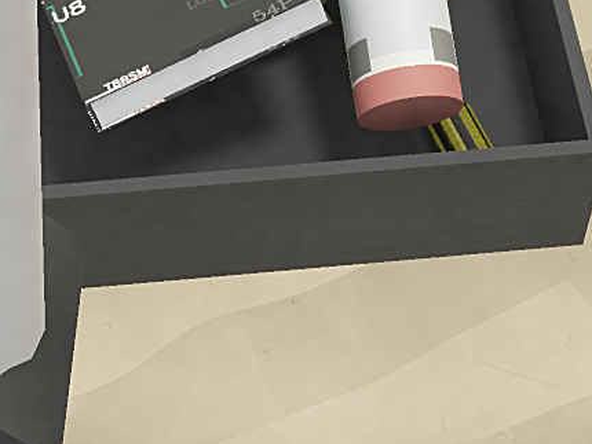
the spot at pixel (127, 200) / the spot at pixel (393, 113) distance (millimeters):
131
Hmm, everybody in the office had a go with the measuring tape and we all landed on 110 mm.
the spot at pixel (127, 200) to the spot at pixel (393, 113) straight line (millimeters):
110
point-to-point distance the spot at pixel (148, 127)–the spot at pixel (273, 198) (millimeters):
100
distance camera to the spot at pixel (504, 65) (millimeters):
790
